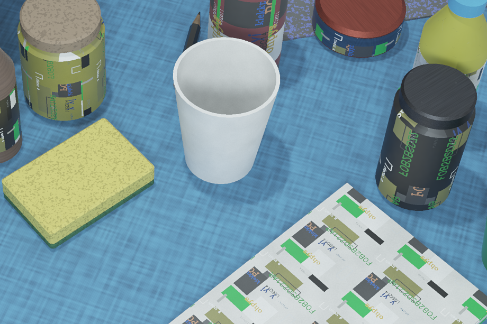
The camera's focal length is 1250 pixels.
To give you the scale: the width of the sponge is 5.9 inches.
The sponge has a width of 5.9 inches.
